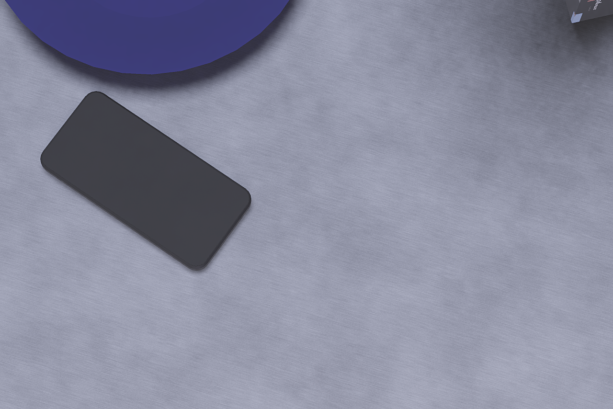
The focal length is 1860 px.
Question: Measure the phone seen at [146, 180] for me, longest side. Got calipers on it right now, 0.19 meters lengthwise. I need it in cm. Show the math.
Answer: Real size ~ 19.0 cm (from the question)
So the length is 19.0 cm.
